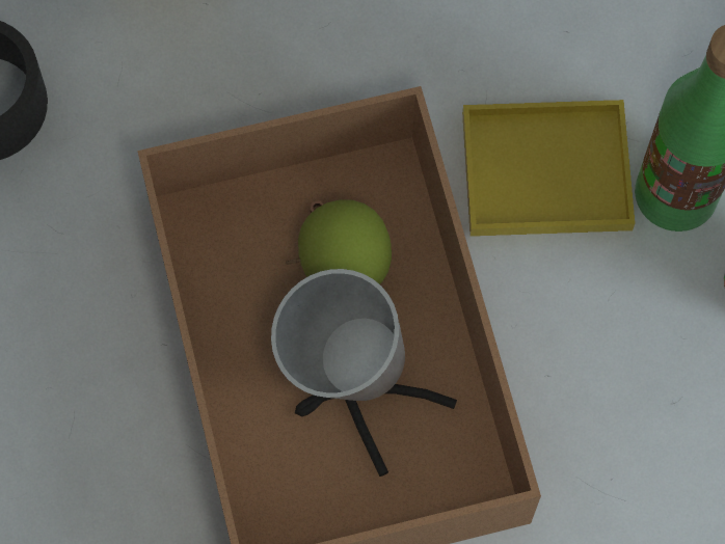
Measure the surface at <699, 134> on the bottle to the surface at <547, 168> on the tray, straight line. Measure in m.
0.17 m
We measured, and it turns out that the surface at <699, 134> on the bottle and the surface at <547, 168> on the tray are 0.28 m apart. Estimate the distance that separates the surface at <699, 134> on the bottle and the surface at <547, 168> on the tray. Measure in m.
0.28 m
